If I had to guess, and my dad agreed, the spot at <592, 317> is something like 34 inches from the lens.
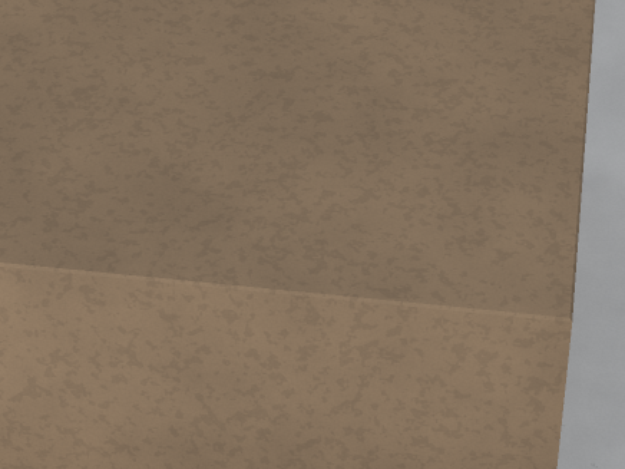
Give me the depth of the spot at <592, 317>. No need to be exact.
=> Approximately 32 inches
